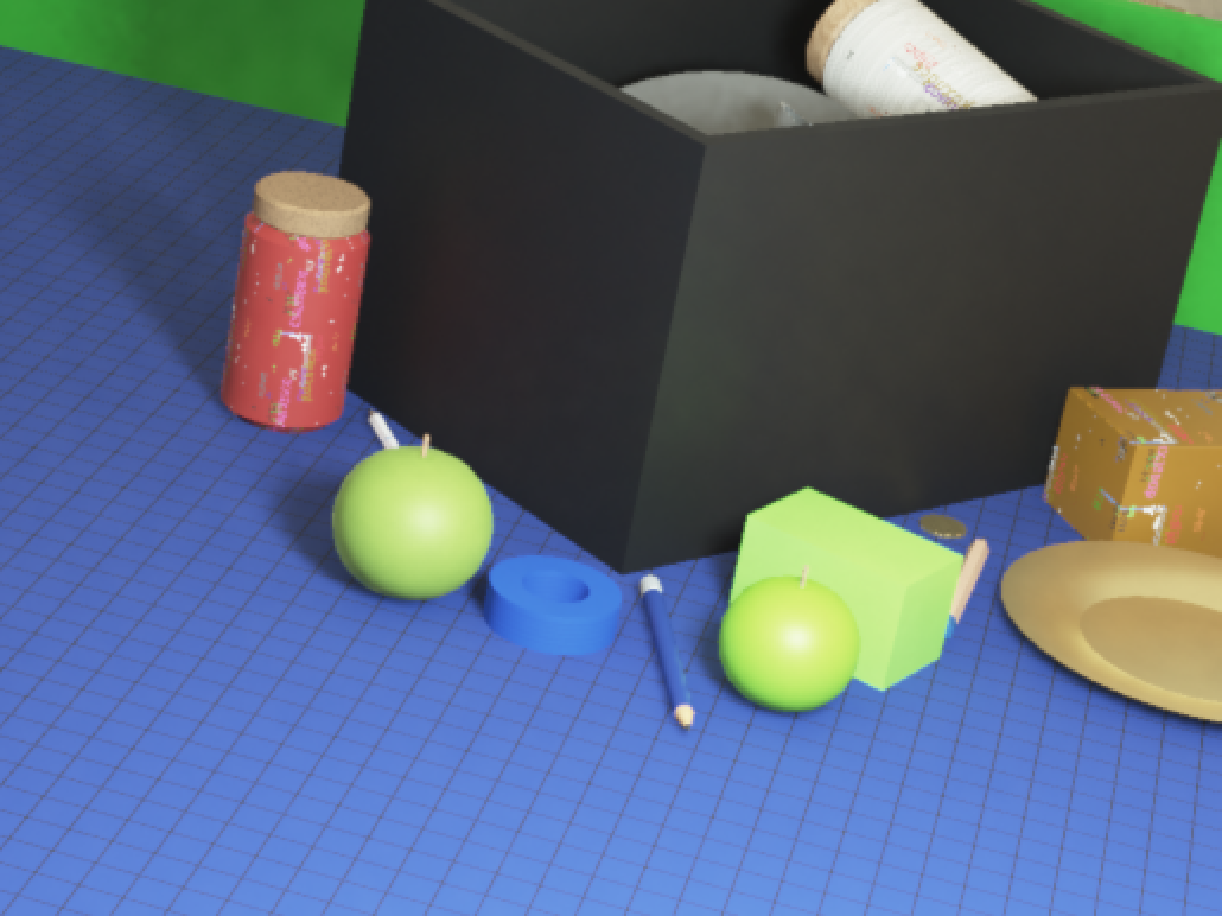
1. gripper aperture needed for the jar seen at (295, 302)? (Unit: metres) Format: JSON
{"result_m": 0.06}
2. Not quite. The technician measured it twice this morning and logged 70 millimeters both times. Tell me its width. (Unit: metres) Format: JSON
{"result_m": 0.07}
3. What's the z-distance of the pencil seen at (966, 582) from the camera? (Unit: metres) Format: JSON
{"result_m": 1.81}
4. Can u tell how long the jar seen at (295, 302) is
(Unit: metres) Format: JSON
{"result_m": 0.15}
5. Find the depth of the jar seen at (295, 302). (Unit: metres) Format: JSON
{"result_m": 1.84}
